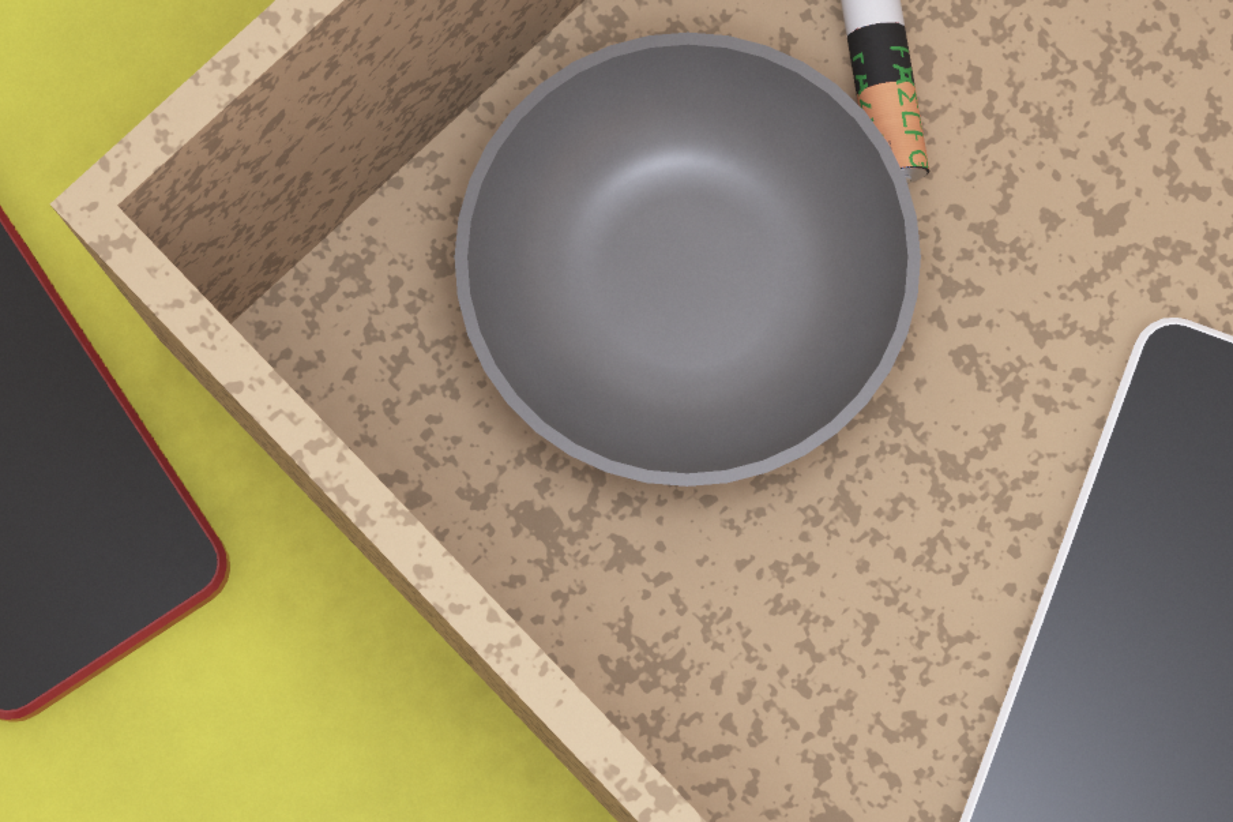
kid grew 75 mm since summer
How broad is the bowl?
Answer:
108 mm.
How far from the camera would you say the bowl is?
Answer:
735 mm.
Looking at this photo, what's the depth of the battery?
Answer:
730 mm.
